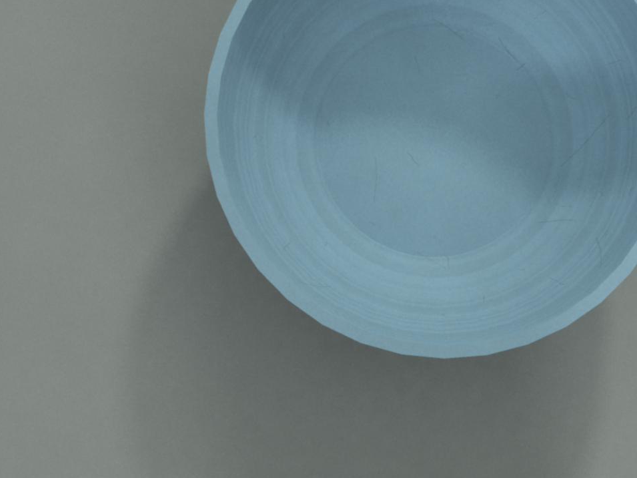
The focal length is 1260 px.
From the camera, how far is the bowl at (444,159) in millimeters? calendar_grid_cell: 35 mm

327 mm.

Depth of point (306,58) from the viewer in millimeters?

324 mm.

